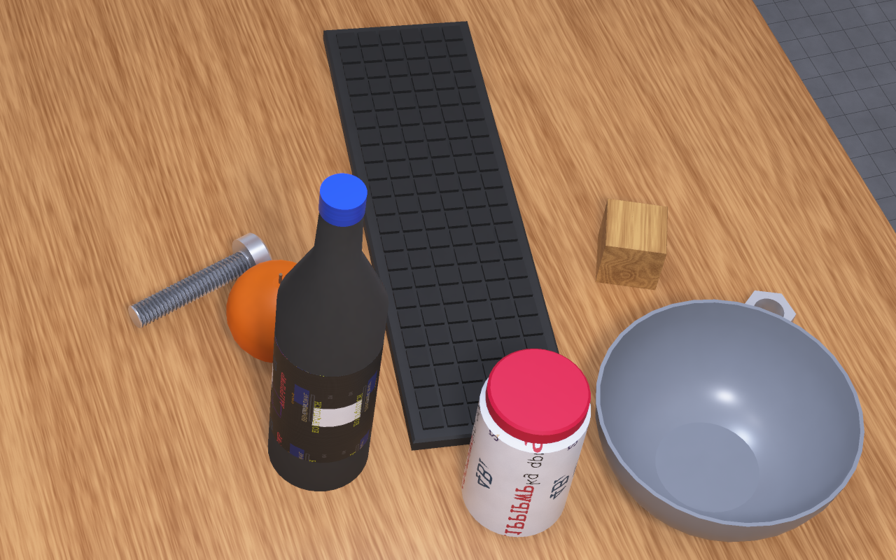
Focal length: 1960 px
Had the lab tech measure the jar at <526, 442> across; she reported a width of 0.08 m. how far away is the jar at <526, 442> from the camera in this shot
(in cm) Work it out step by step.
Physical size ≈ 8.0 cm (as stated)
Edge pixels: (473, 429), (579, 456)
Size in the image = √((579 − 473)² + (456 − 429)²) = 109 px
Depth = focal length × physical size / size in the image = 1960 × 8.0 / 109 = 143.9 cm
